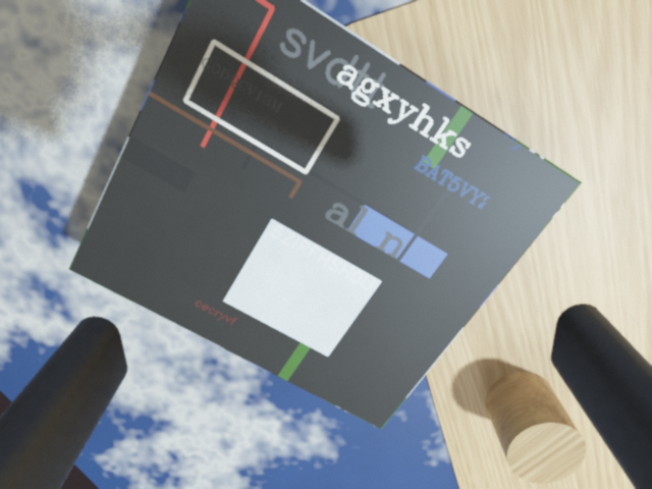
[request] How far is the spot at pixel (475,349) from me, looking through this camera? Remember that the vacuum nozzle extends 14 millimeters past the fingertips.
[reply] Maybe 260 millimeters.
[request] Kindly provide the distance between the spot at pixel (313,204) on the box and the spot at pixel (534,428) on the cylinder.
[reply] Just about 142 millimeters.
